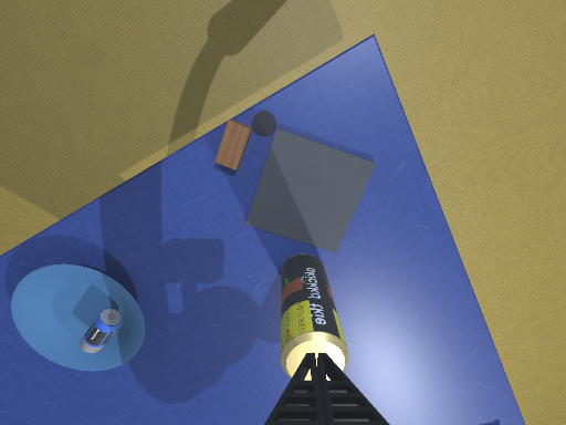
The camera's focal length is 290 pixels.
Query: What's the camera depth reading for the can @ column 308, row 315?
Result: 23.8 centimeters.
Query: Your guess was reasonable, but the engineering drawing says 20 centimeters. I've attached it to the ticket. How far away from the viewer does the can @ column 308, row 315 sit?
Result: 20 centimeters.
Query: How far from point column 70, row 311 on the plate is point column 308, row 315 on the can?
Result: 26.1 centimeters.
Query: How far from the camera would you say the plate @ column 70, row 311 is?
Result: 30.4 centimeters.
